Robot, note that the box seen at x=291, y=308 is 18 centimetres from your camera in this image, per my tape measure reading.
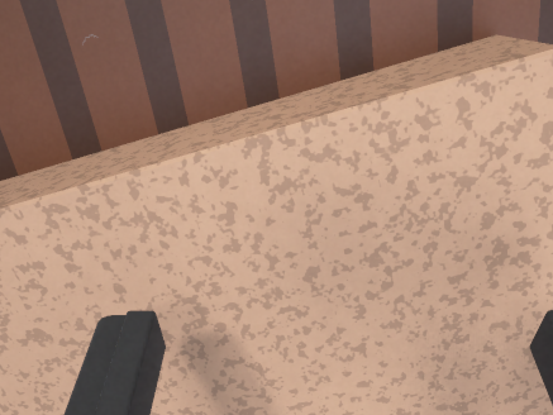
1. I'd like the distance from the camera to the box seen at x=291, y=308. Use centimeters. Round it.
18 centimetres.
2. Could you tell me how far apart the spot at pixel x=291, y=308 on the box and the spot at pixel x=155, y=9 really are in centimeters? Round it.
12 centimetres.
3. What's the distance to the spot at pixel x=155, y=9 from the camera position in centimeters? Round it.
20 centimetres.
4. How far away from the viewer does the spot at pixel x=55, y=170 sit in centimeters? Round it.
21 centimetres.
